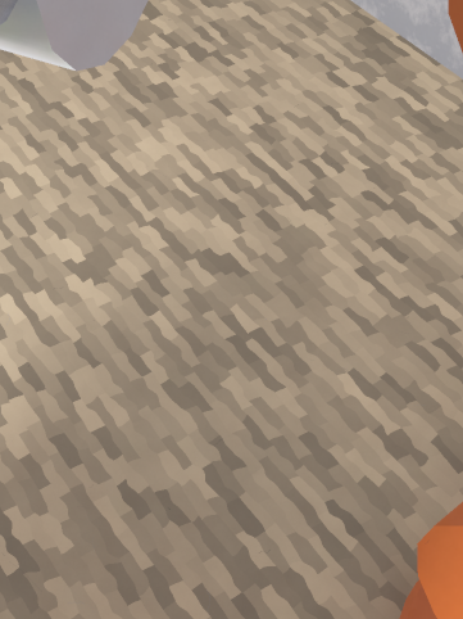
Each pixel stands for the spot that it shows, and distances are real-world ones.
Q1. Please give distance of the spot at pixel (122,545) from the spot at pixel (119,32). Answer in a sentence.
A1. Measured point to point, the spot at pixel (122,545) and the spot at pixel (119,32) are 35.6 centimeters apart.

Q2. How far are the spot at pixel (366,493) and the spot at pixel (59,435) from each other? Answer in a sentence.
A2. Going straight from the spot at pixel (366,493) to the spot at pixel (59,435) covers 21.6 centimeters.

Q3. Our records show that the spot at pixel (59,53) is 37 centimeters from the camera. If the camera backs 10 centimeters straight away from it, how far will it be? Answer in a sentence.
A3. Going by the figure you gave, it's 47 centimeters.

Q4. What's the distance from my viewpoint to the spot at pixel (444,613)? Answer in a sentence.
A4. The camera sees the spot at pixel (444,613) at a depth of 49.6 centimeters.

